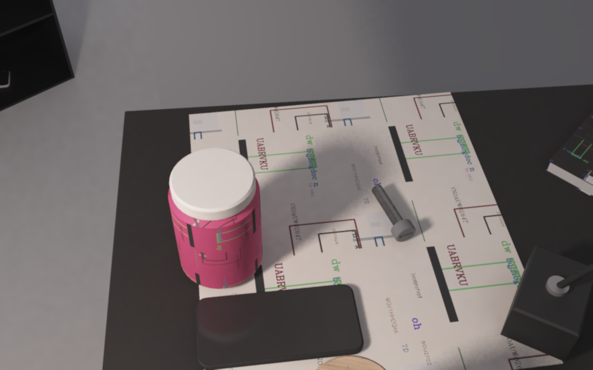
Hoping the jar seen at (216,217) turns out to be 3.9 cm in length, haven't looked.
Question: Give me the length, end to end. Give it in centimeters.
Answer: approx. 13.5 cm

